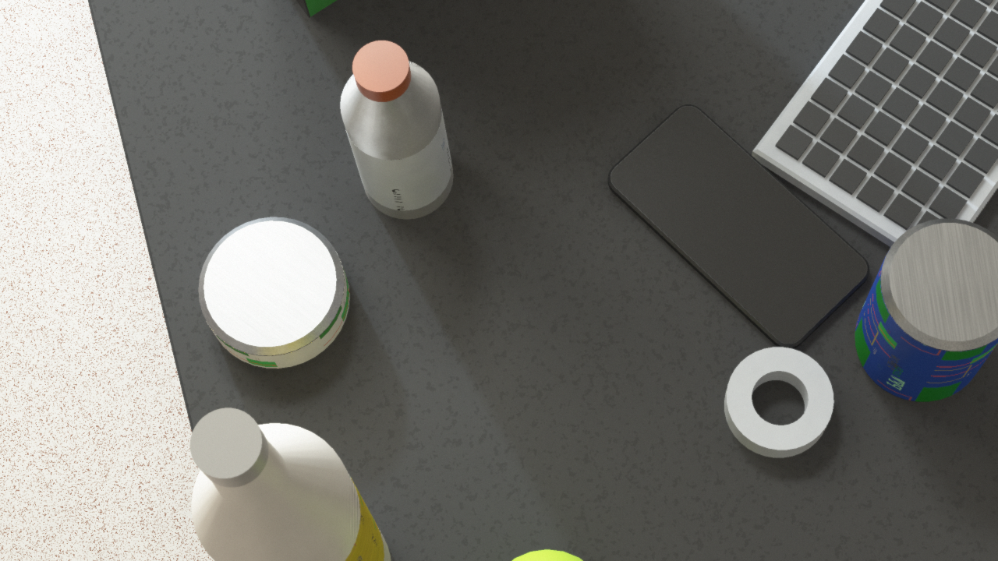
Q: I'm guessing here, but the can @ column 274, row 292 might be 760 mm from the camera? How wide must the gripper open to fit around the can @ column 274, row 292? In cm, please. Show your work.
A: Depth ≈ 106.7 cm
Edge pixels: (209, 325), (339, 260)
Apparent size = √((339 − 209)² + (325 − 260)²) = 145 px
Focal length ≈ 1850 px
Actual size = depth × apparent size ÷ focal length = 106.7 × 145 ÷ 1850 = 8.4 cm
